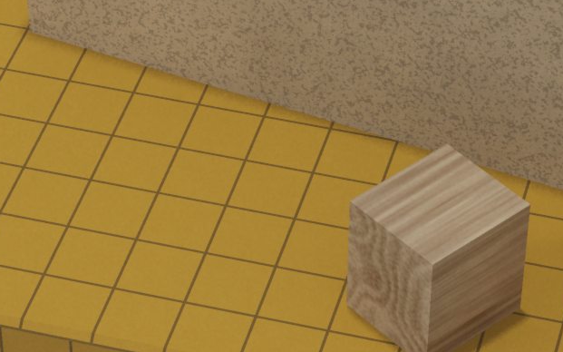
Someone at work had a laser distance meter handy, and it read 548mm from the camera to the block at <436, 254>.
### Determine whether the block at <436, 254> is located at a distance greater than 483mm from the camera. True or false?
True.

